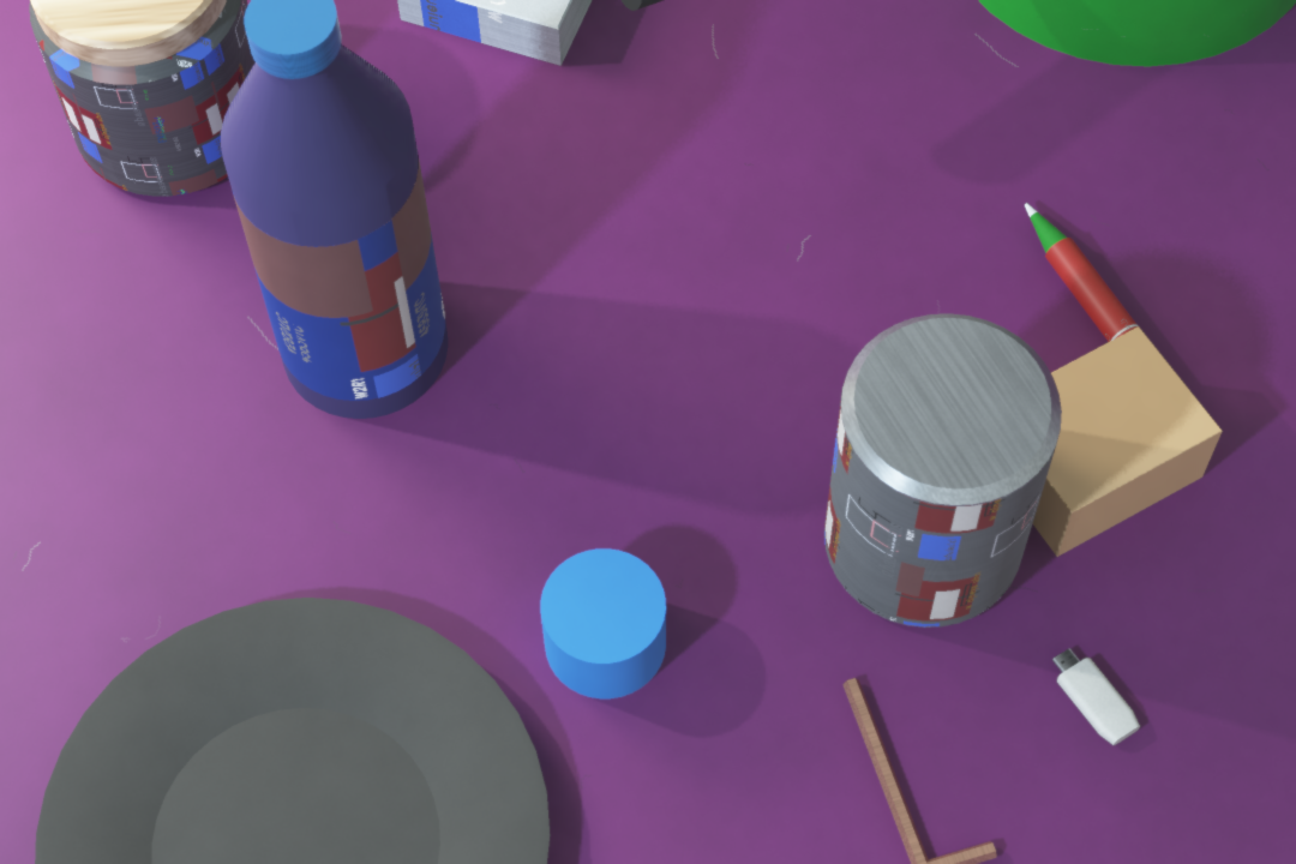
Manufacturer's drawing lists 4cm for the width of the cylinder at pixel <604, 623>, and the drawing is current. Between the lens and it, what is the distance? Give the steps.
Actual size = 4.0 cm (as stated)
Edges: (543, 623), (665, 623)
Apparent size = 665 - 543 = 122 px
Focal length ≈ 2380 px
Distance from the camera = focal length * actual size / apparent size = 2380 * 4.0 / 122 = 78.0 cm
